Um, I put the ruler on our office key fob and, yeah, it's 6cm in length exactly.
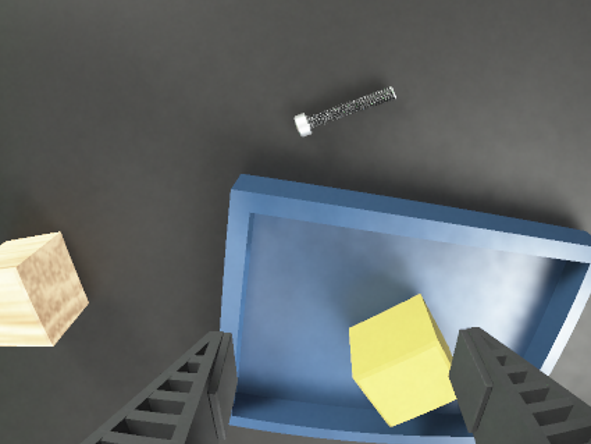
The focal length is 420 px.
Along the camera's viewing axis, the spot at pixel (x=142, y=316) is 18.4cm out.
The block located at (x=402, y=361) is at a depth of 14cm.
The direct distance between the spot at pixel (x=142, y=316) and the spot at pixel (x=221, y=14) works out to 13.4cm.
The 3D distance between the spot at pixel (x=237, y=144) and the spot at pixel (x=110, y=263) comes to 8cm.
